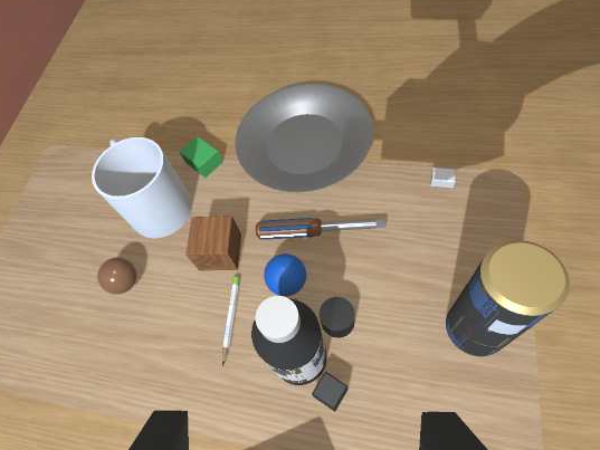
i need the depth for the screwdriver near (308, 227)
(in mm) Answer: 446 millimeters
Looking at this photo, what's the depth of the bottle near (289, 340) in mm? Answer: 295 millimeters
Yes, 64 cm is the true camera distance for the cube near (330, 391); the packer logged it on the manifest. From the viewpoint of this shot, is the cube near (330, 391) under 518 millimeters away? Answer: no
